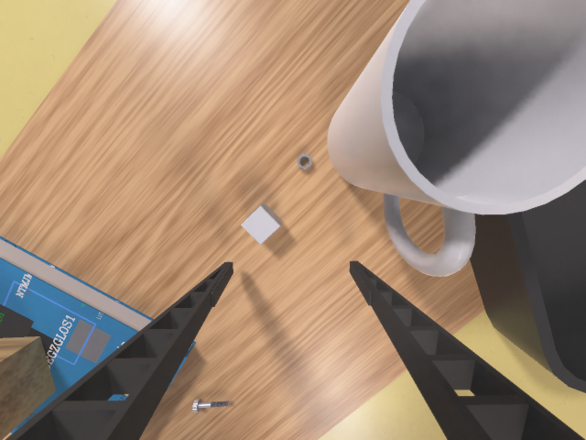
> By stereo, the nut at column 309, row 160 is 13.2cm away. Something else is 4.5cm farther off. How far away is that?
17.7cm
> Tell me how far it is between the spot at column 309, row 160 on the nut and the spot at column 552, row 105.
around 9.1cm
